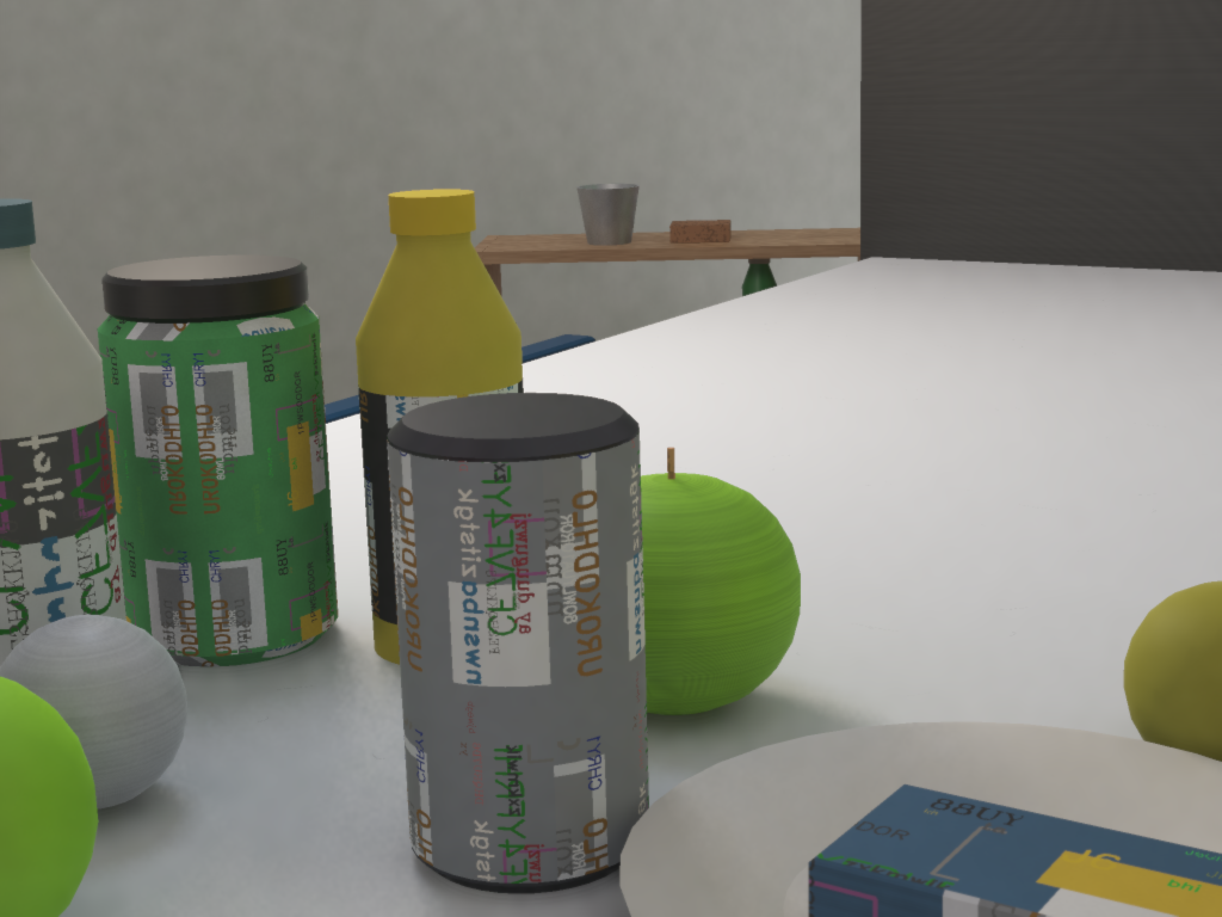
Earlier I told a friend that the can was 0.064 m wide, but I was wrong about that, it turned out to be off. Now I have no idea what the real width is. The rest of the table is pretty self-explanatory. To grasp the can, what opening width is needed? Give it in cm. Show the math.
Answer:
Depth ≈ 48.3 cm
Endpoints: (399, 648), (644, 637)
Size in the image = √((644 − 399)² + (648 − 637)²) = 245 px
Focal length ≈ 1850 px
True size = depth × size in the image / focal length = 48.3 × 245 / 1850 = 6.4 cm
